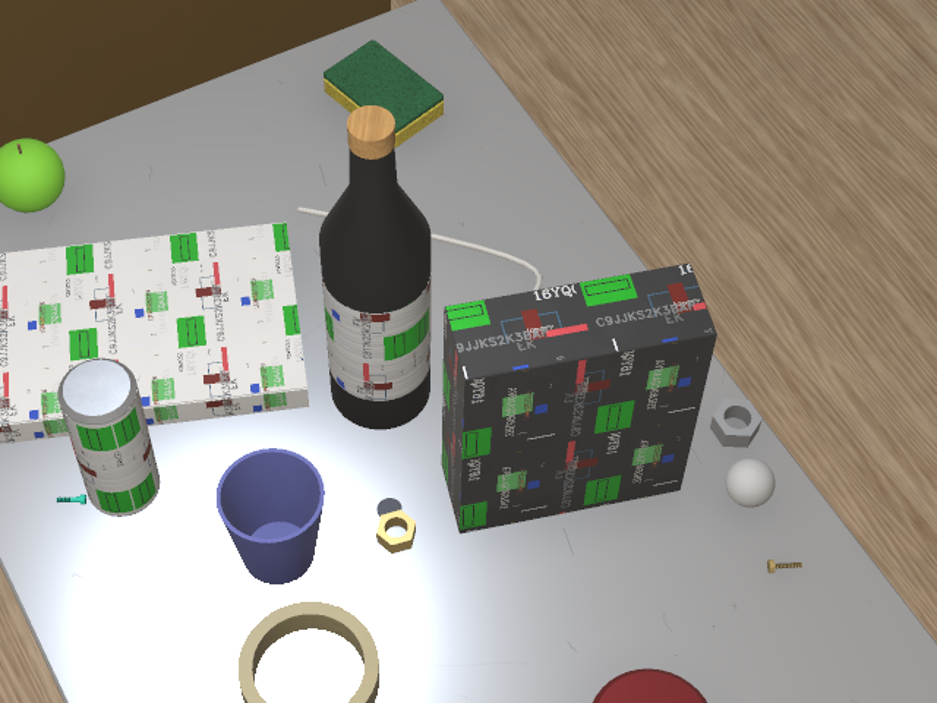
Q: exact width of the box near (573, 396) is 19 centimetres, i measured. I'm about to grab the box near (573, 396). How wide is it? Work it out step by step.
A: True span ≈ 19.0 cm (given)
There's nothing to calculate: the width is 19.0 cm.
